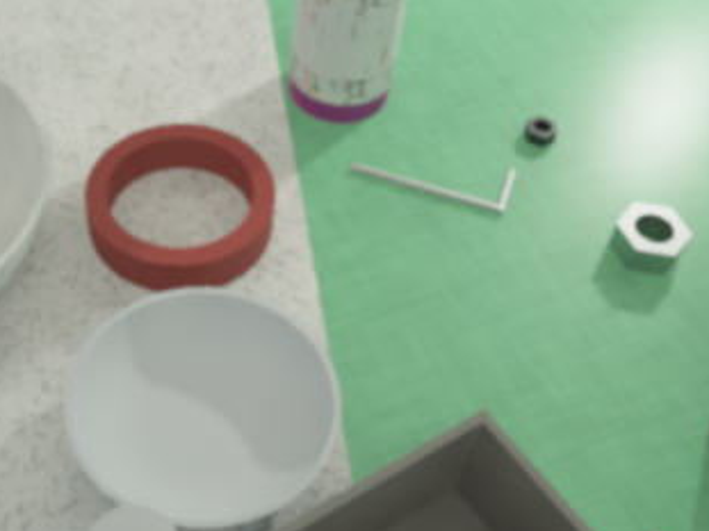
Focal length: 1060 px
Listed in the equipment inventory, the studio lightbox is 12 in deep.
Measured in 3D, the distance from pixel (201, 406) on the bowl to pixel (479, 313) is 5.9 in.
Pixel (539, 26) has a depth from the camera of 27 in.
